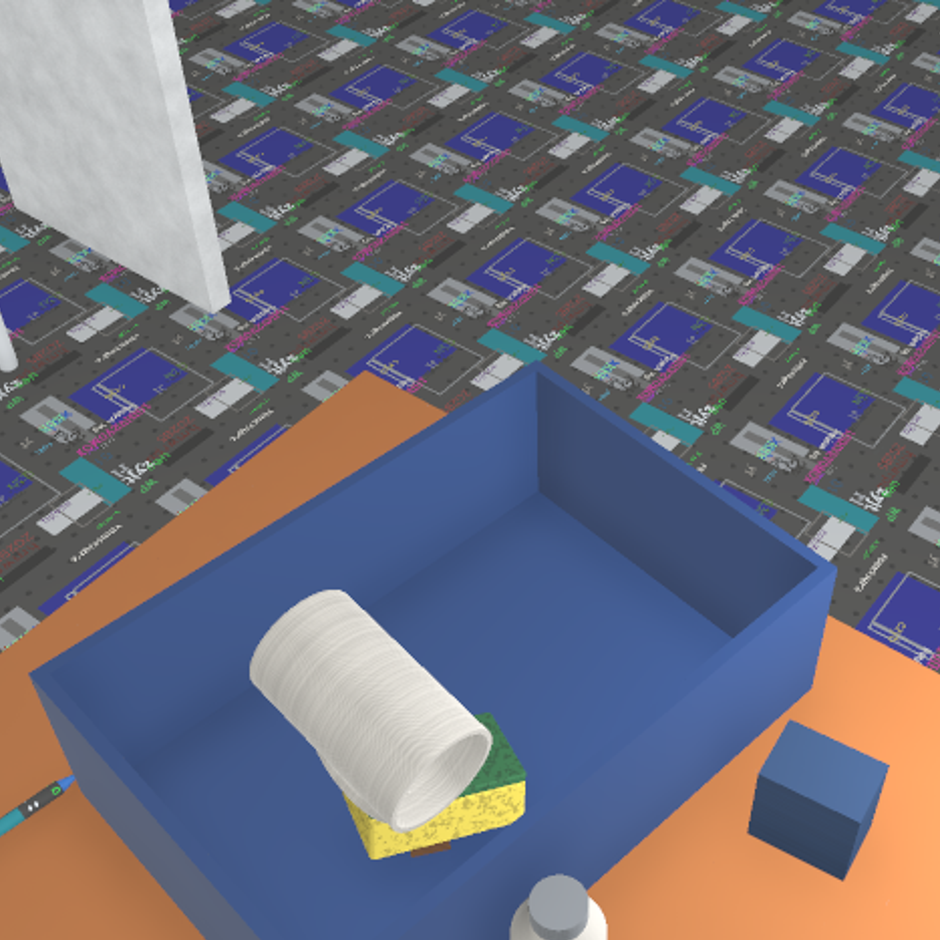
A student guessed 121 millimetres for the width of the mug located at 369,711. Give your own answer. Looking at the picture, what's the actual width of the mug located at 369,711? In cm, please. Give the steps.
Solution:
Depth ≈ 70.4 cm
Edge pixels: (321, 755), (416, 660)
Size in pixels = √((416 − 321)² + (755 − 660)²) = 134 px
Focal length ≈ 1400 px
Real size = depth × size in pixels / focal length = 70.4 × 134 / 1400 = 6.7 cm
